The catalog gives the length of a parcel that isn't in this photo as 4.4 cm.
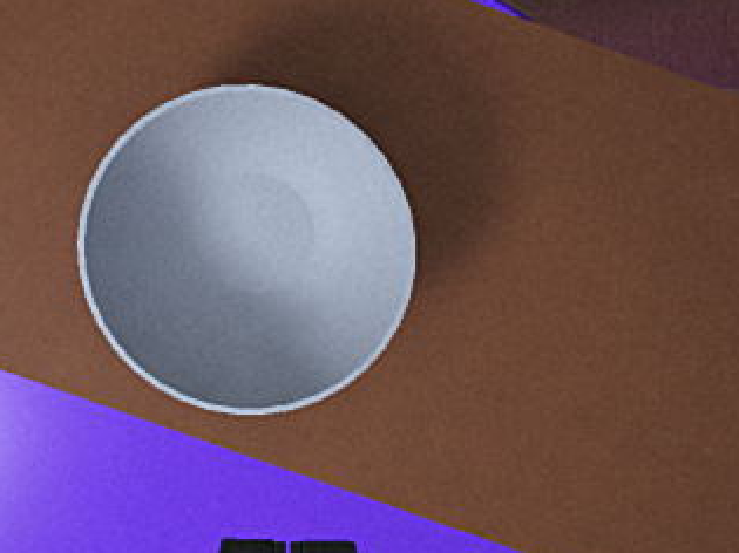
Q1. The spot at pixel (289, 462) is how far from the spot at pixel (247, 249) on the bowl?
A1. 12.4 cm.

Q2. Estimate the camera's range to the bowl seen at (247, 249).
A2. 39.7 cm.

